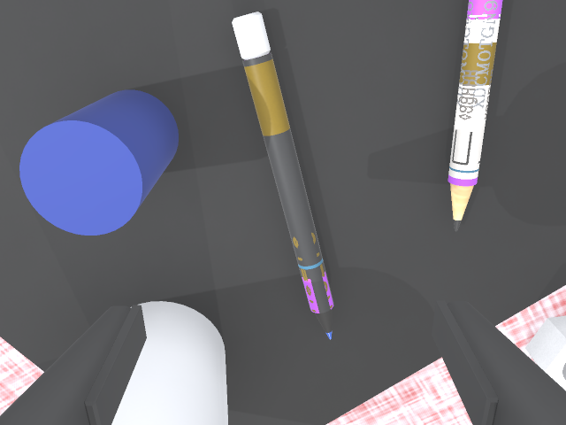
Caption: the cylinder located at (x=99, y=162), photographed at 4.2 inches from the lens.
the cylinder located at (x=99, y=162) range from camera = 4.2 inches
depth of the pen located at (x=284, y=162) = 5.8 inches
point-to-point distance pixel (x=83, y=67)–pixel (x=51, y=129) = 1.9 inches
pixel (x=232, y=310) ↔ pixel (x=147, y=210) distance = 1.9 inches
